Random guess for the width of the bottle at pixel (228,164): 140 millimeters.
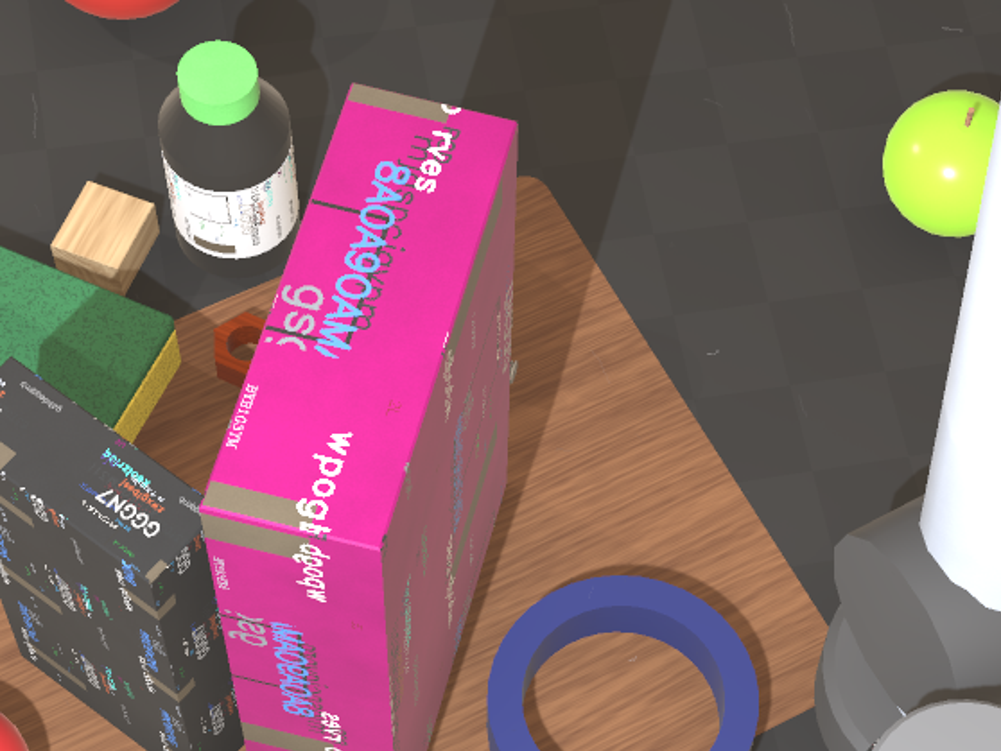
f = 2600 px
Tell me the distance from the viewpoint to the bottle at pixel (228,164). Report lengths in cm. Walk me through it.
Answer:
Actual size ≈ 4.9 cm
Endpoints: (166, 169), (292, 149)
Apparent size = √((292 − 166)² + (169 − 149)²) = 128 px
Depth = focal length × actual size ÷ apparent size = 2600 × 4.9 ÷ 128 = 99.5 cm
